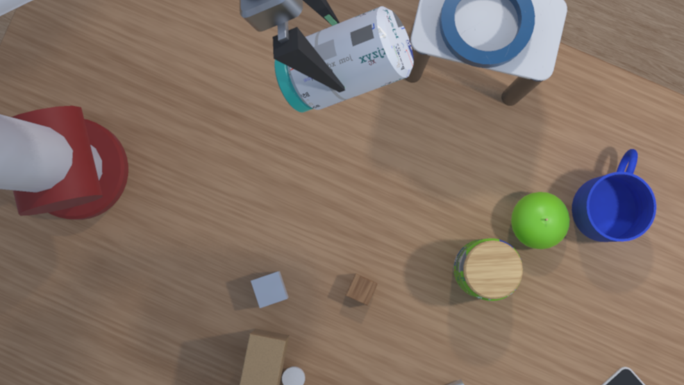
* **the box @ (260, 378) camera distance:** 129 cm
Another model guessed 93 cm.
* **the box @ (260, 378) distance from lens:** 129 cm
